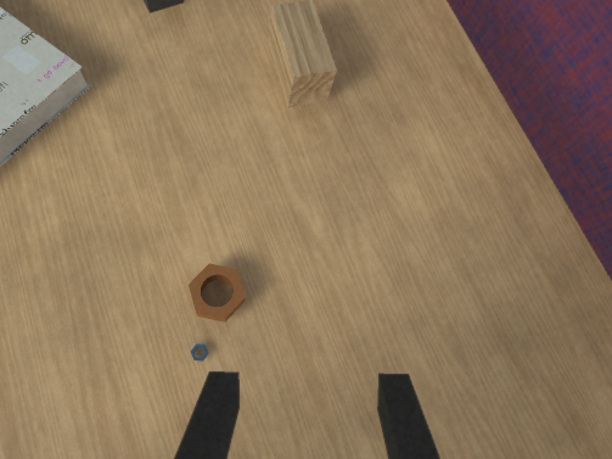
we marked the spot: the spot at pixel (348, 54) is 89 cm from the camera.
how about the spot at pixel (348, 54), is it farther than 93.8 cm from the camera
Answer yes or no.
No
